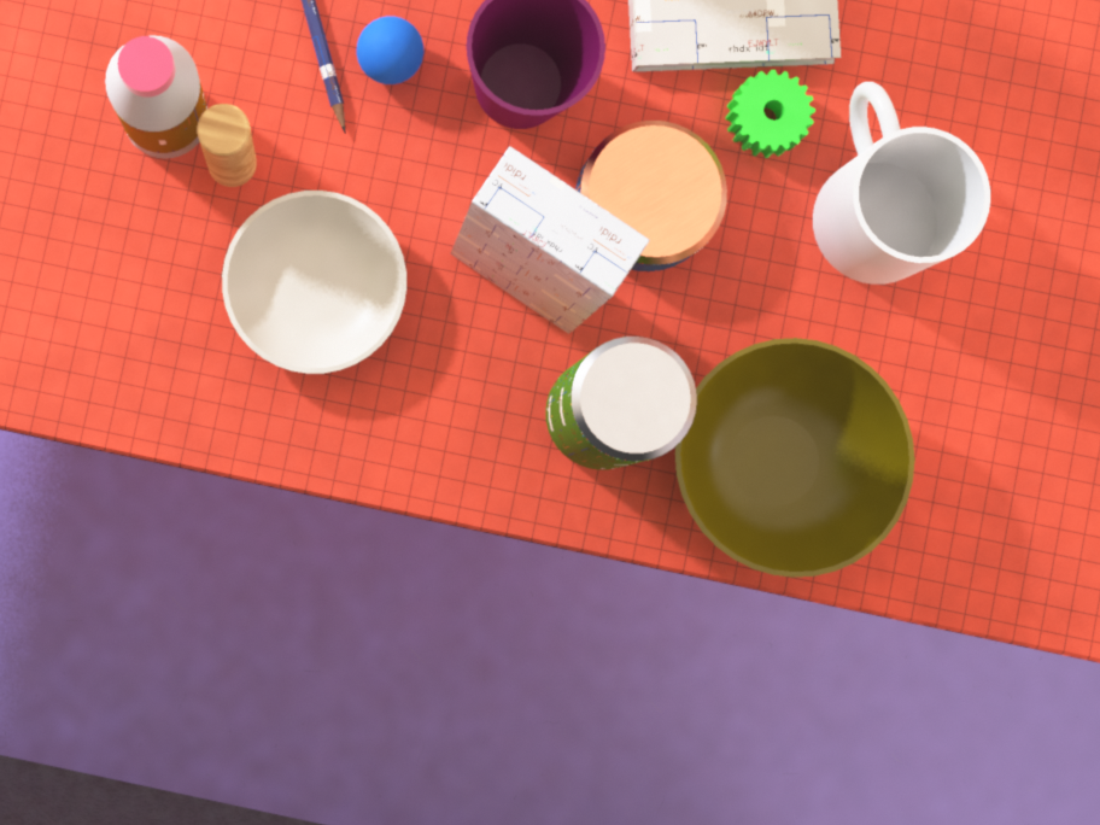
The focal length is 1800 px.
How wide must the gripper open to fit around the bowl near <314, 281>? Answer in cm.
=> about 10.7 cm
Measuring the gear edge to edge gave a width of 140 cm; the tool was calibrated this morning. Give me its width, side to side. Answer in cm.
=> 140 cm can't be right. It looks like about 4.7 cm.
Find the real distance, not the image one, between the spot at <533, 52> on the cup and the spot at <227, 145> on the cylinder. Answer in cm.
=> about 21.2 cm
